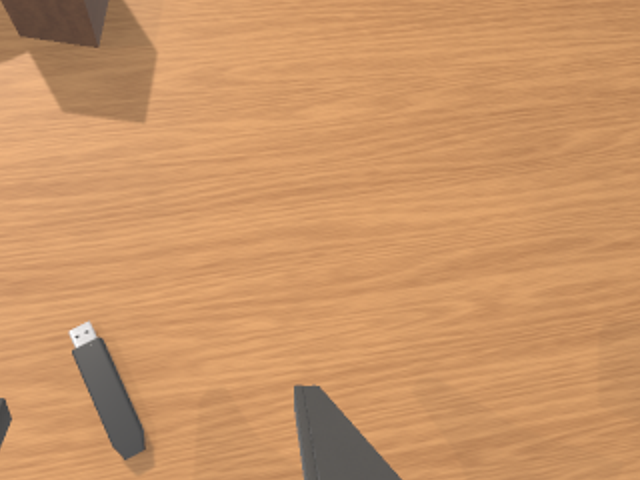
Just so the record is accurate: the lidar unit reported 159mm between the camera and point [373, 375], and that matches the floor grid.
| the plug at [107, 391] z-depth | 136mm |
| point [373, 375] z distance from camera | 159mm |
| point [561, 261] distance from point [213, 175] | 113mm |
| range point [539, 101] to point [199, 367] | 144mm |
